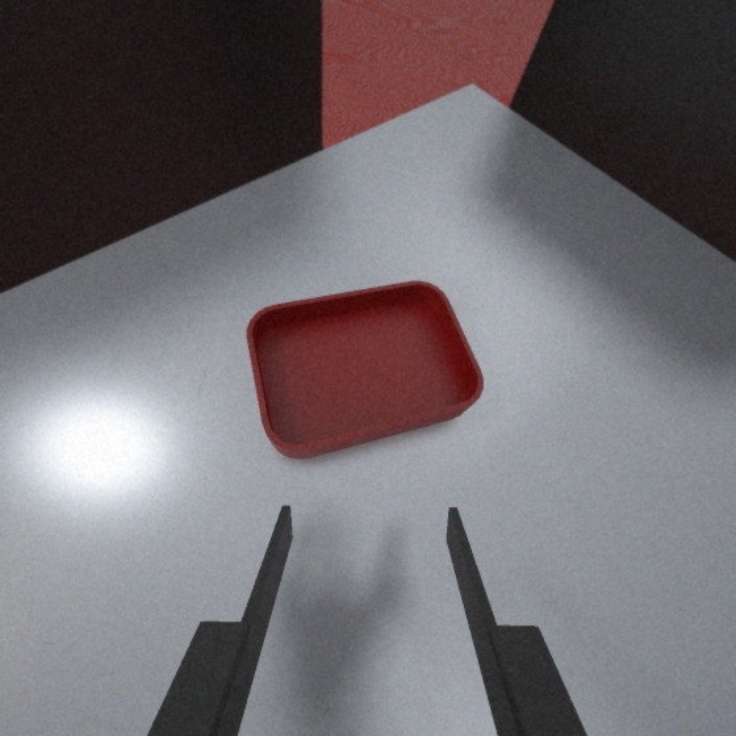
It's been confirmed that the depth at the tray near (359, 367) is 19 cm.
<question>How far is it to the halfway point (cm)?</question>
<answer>9.5 cm</answer>
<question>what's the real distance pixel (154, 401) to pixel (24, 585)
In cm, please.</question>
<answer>8.2 cm</answer>
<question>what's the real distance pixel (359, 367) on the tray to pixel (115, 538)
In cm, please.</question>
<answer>13 cm</answer>
